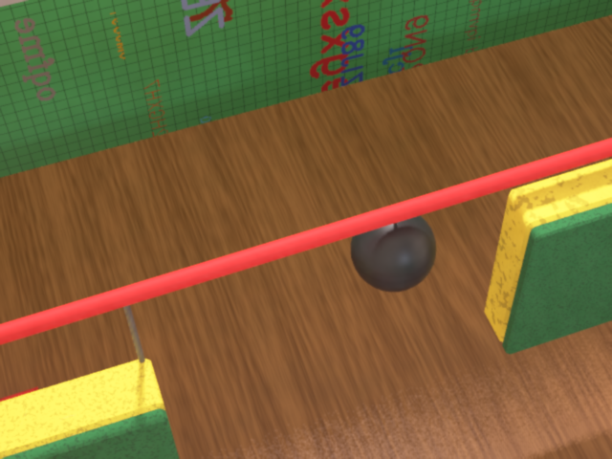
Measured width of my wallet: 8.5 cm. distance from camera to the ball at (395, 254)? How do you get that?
Physical size ≈ 3.4 cm
Edge pixels: (356, 270), (435, 245)
Size in the image = √((435 - 356)² + (270 - 245)²) = 83 px
Focal length ≈ 1090 px
Distance from the camera = focal length · physical size / size in the image = 1090 · 3.4 / 83 = 44.7 cm
